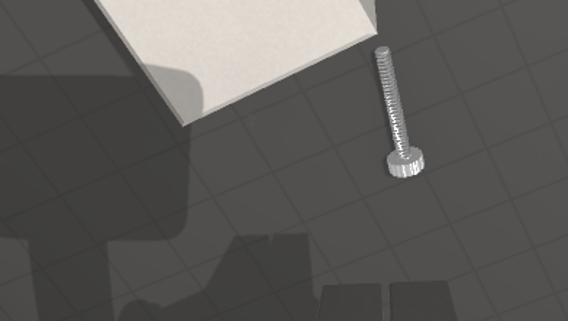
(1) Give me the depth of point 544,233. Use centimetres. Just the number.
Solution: 23.4
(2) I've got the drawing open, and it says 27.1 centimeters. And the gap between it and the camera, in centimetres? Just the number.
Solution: 27.1
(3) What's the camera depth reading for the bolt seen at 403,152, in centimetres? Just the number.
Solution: 25.4
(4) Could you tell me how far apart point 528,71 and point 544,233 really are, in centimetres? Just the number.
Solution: 4.6
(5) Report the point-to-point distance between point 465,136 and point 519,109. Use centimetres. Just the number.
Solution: 1.4
